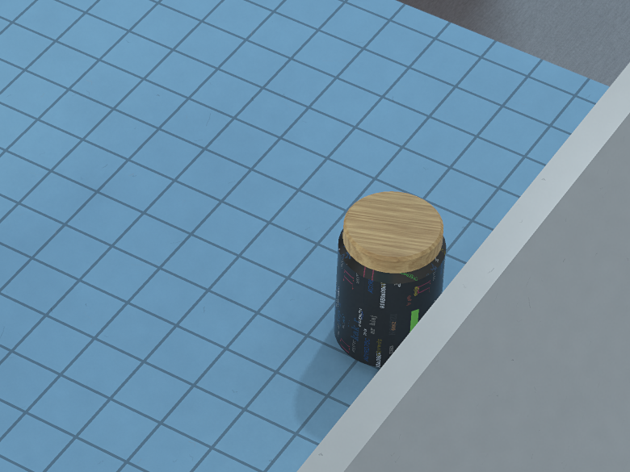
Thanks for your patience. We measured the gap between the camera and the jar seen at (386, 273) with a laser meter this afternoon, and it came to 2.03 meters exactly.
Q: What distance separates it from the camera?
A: 2.03 meters
